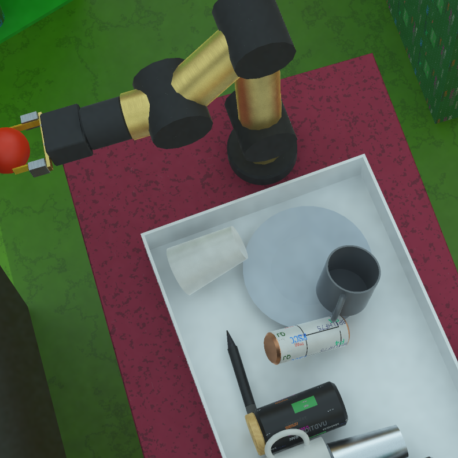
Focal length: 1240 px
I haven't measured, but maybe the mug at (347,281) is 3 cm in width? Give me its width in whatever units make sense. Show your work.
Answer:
Distance from the camera ≈ 198.8 cm
Endpoints: (321, 272), (370, 296)
Size in the image = √((370 − 321)² + (296 − 272)²) = 55 px
Actual size = distance from the camera × size in the image / focal length = 198.8 × 55 / 1240 = 8.8 cm
